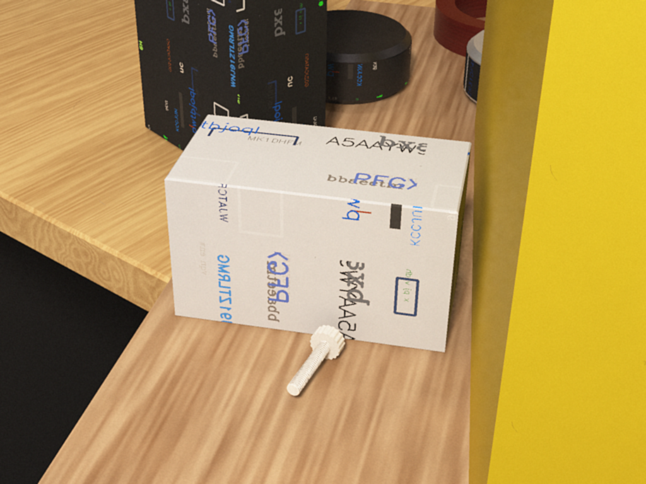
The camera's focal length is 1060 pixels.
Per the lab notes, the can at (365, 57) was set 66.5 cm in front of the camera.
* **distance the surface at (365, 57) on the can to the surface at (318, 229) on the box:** 24.4 cm
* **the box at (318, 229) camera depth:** 45 cm
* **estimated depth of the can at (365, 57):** 66.5 cm
